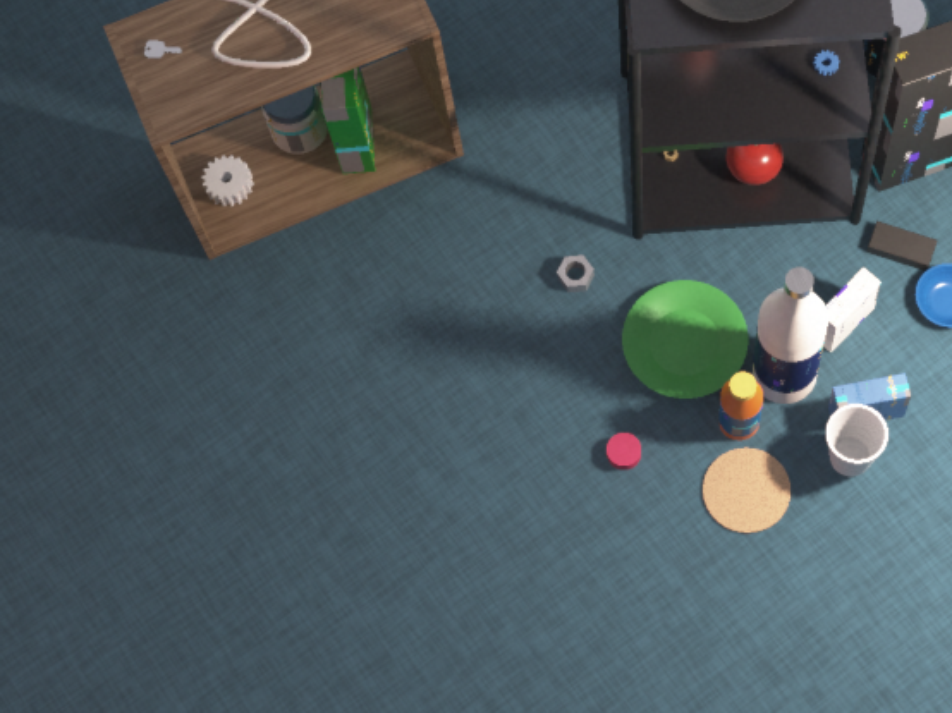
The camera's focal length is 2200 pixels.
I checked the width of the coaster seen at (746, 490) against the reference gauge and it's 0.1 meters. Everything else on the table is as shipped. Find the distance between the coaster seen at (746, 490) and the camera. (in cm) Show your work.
True size = 10.0 cm (your figure)
Edge pixels: (703, 490), (789, 490)
Size in pixels = 789 - 703 = 86 px
Distance = focal length * true size / size in pixels = 2200 * 10.0 / 86 = 255.8 cm
